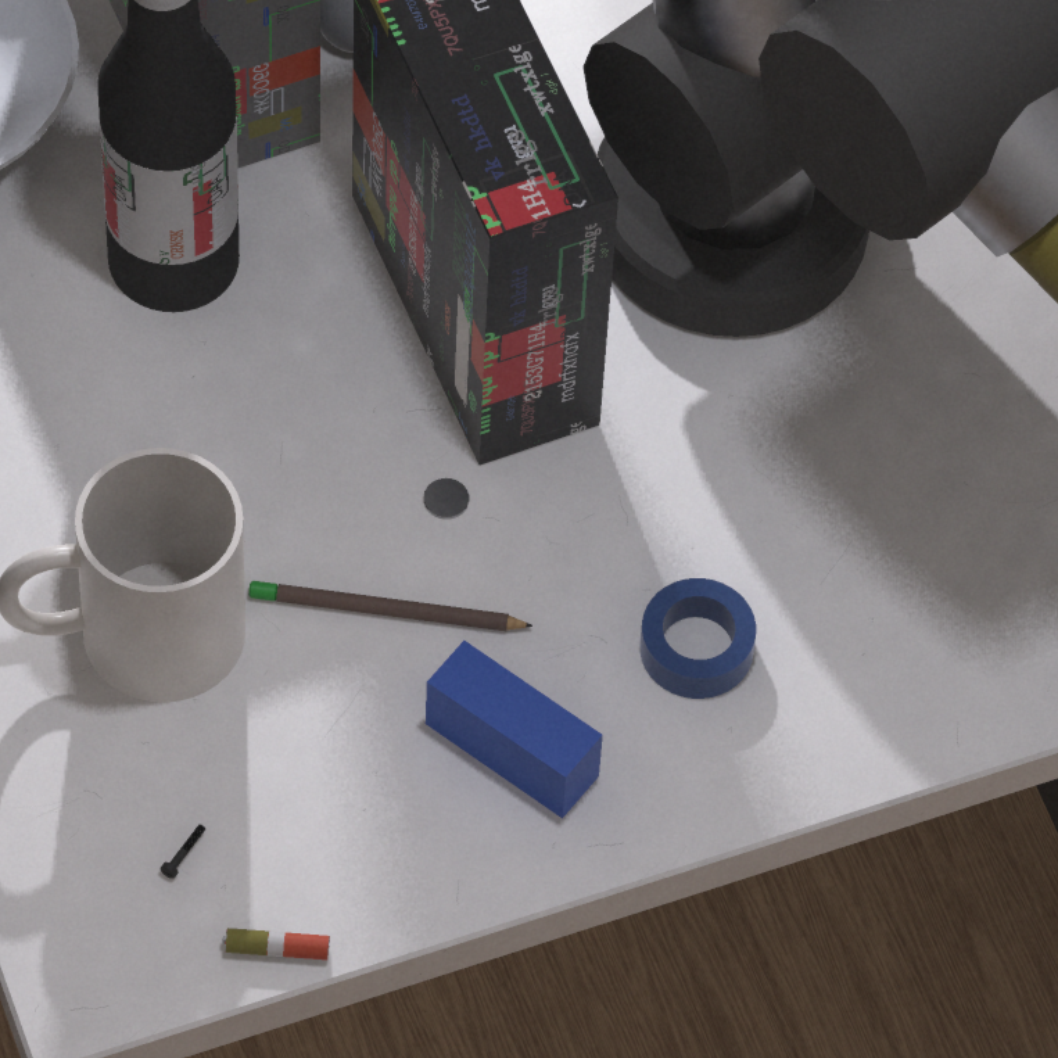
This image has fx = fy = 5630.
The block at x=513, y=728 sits 2.4 m from the camera.
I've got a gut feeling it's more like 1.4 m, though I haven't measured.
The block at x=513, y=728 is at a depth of 2.4 m.
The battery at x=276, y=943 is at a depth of 2.4 m.
